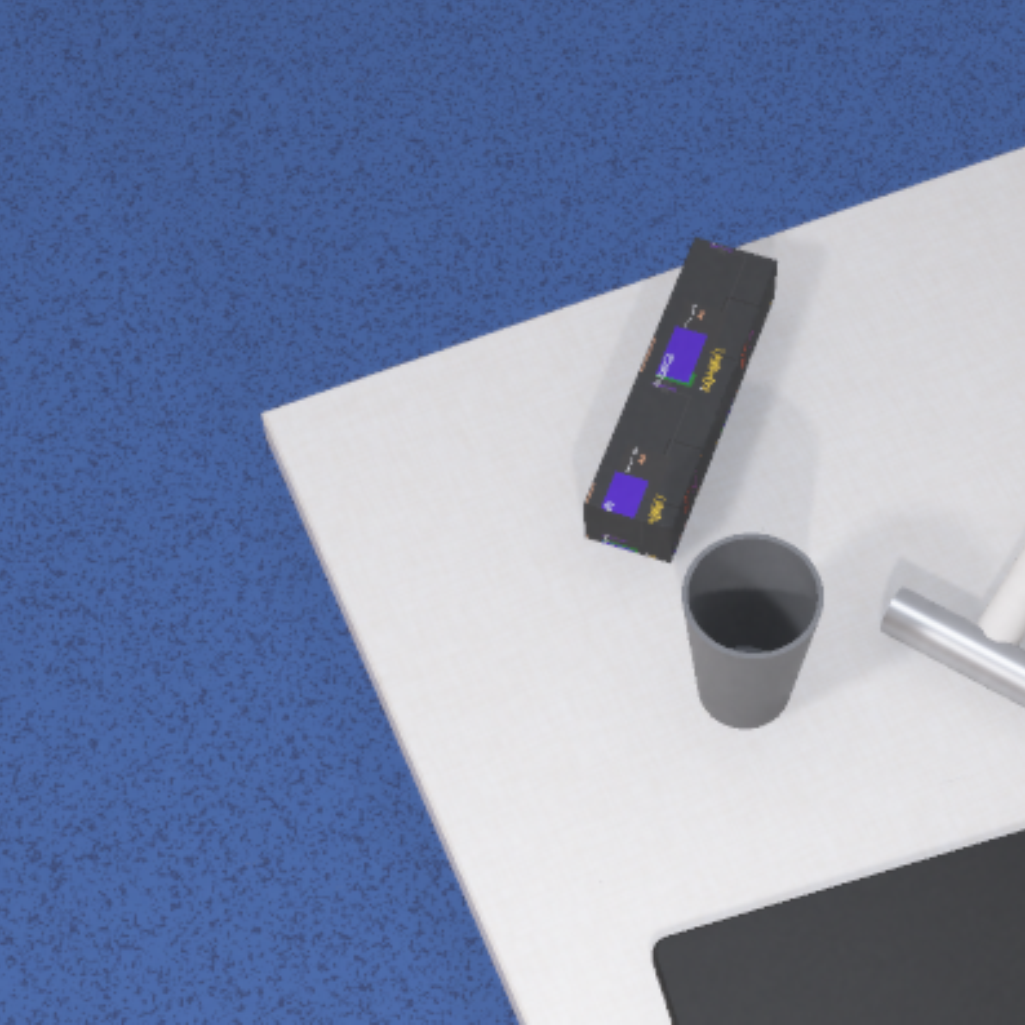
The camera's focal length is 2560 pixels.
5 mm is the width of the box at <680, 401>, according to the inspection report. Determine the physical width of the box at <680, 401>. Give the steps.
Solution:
5 mm can't be right, so I'll go by the picture.
Depth ≈ 138.7 cm
Edges: (636, 381), (725, 416)
Size in pixels = √((725 − 636)² + (416 − 381)²) = 96 px
True size = depth × size in pixels ÷ focal length = 138.7 × 96 ÷ 2560 = 5.2 cm
